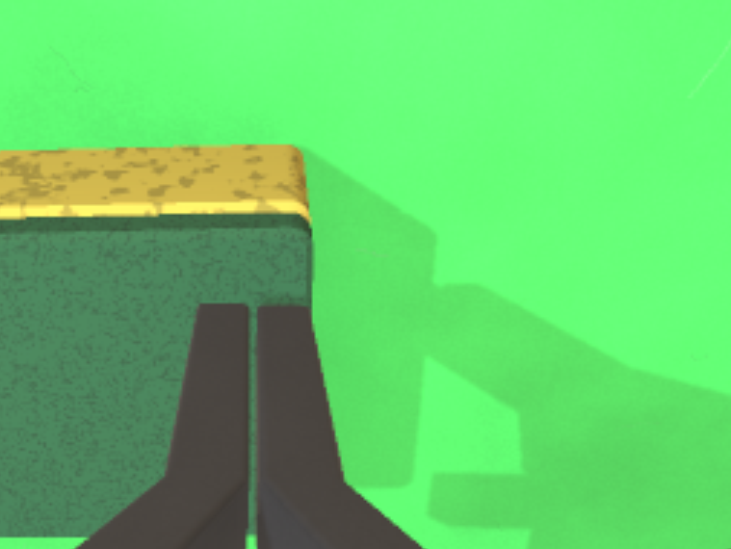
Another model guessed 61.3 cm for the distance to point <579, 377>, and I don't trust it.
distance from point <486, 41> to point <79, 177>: 6.5 cm
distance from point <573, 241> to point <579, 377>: 3.2 cm
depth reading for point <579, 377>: 18.4 cm
